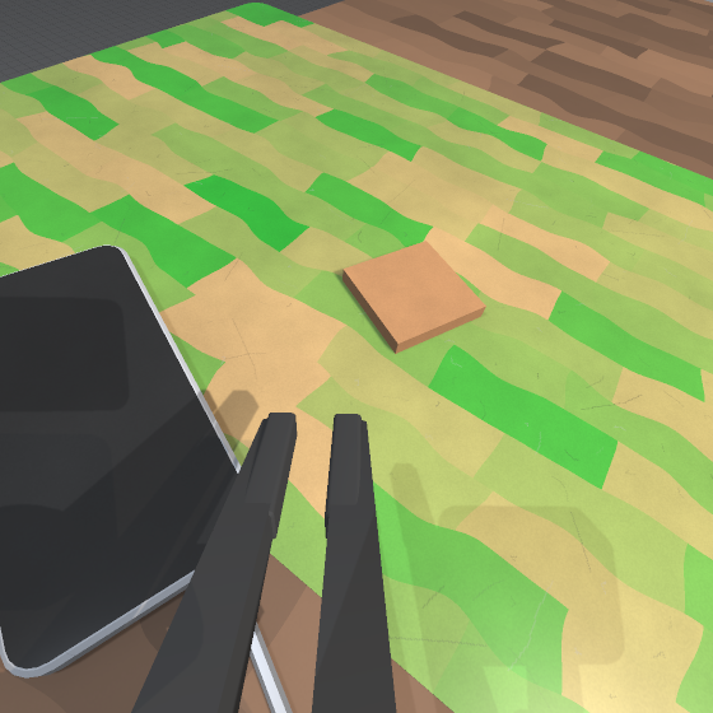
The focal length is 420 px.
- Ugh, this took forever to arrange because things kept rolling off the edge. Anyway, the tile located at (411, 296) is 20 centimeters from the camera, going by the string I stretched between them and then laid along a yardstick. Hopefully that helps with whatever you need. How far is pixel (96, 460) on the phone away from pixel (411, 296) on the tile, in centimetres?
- 14.4 centimeters.
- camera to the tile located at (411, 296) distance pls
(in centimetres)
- 20 centimeters.
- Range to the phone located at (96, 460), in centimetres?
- 14.4 centimeters.
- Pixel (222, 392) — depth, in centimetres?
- 17.2 centimeters.
